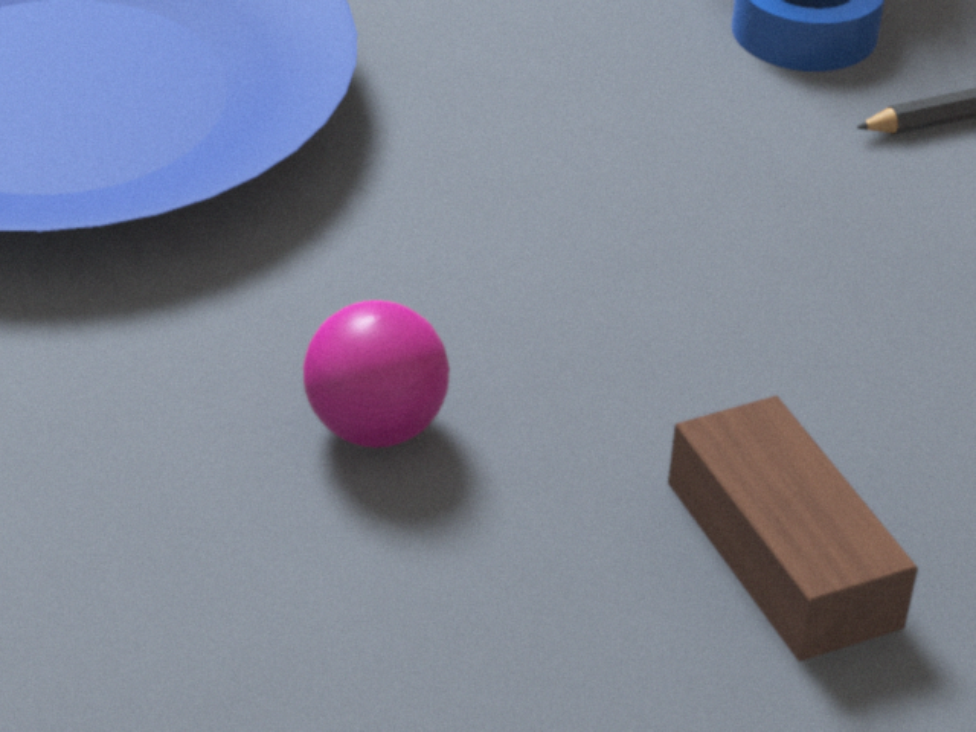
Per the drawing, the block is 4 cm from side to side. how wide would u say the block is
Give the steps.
Physical size ≈ 4.0 cm (from the question)
There's nothing to calculate: the width is 4.0 cm.
